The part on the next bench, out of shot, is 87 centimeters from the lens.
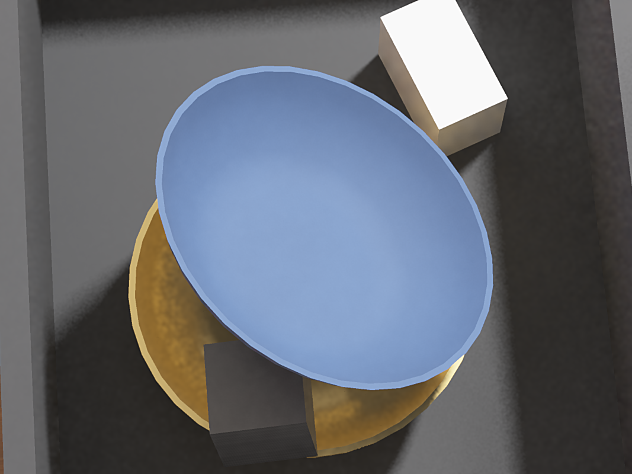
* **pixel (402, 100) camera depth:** 120.4 centimeters.
